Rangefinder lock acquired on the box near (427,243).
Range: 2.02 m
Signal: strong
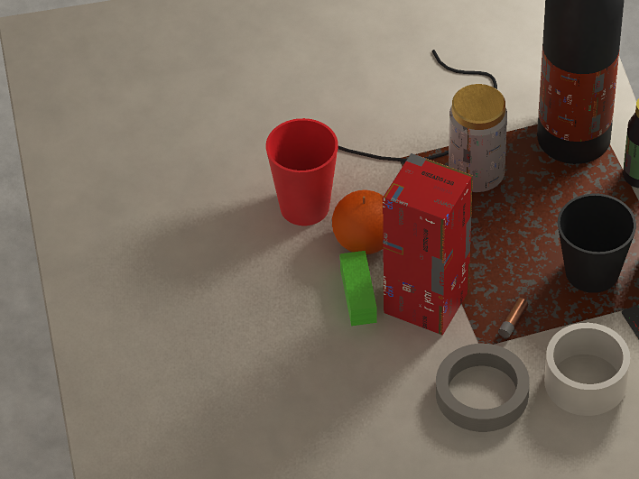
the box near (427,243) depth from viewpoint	2.02 m.
